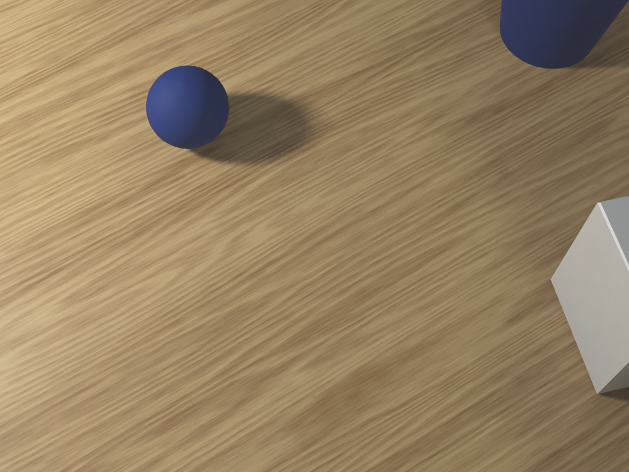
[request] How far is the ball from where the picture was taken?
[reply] 444 millimeters.
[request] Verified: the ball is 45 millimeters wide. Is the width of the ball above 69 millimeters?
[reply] No.
